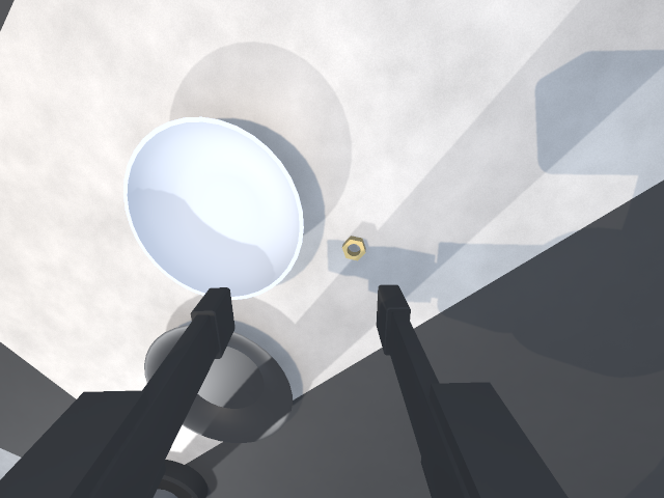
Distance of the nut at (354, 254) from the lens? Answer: Its depth is about 241 mm.
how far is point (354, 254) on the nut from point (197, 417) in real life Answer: About 251 mm.
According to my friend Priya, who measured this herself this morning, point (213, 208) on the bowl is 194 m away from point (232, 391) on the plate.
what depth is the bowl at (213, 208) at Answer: 244 mm or so.
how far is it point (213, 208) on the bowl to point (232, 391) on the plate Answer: I think there's been a mix-up: it looks like 194 mm, not 194 m.
